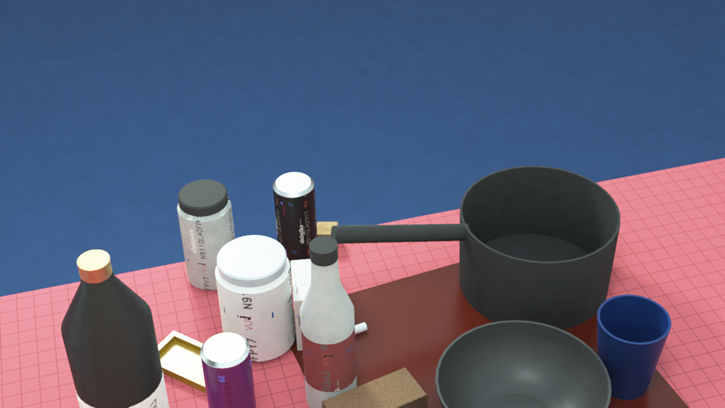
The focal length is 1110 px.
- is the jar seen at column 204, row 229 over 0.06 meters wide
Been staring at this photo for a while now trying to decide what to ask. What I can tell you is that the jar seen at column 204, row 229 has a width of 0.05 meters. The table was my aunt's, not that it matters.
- no
